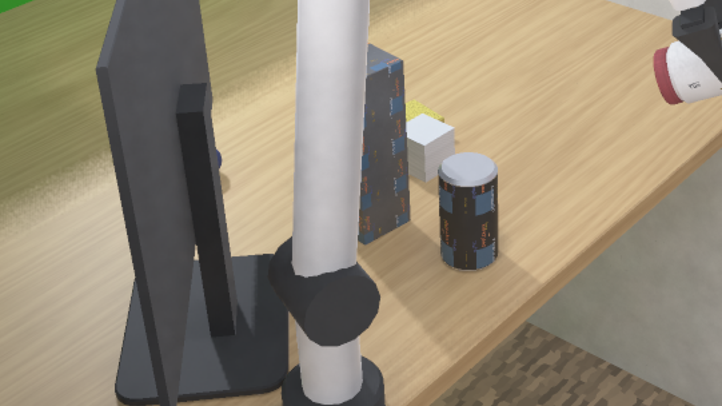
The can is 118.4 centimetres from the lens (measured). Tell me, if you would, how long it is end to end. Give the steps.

Depth = 118.4 cm (as stated)
Endpoints: (467, 152), (467, 270)
Apparent size = 270 - 152 = 118 px
Focal length ≈ 1200 px
Actual size = depth · apparent size / focal length = 118.4 · 118 / 1200 = 11.6 cm
